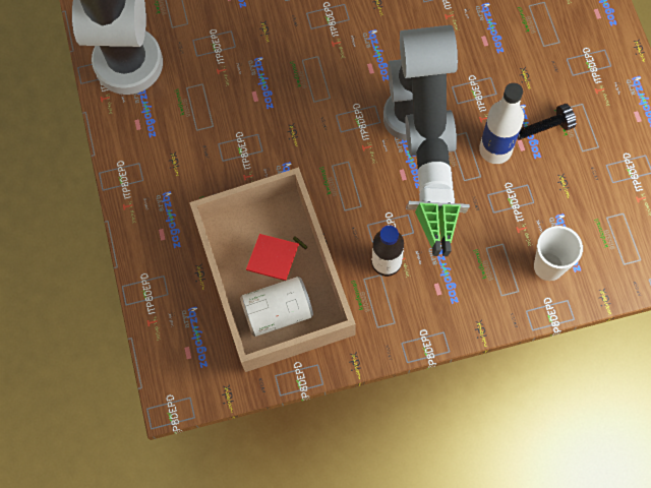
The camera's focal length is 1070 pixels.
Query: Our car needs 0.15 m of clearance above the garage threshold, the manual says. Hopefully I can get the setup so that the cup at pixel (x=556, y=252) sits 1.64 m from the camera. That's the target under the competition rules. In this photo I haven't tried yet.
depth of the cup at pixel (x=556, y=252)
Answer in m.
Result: 1.88 m
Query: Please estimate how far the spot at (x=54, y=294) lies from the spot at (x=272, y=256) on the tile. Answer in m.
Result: 0.94 m
